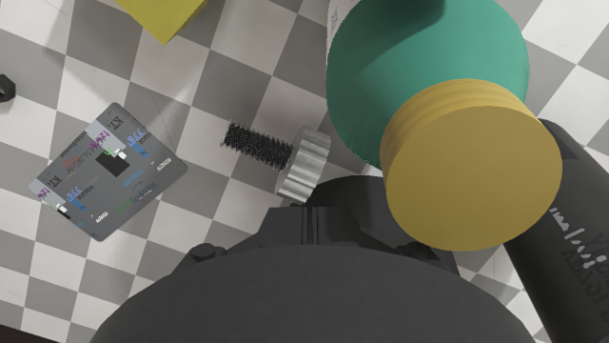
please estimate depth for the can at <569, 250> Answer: 6.3 inches
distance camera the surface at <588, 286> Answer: 5.7 inches
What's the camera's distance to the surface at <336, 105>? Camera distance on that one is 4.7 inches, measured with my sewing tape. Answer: 4.7 inches
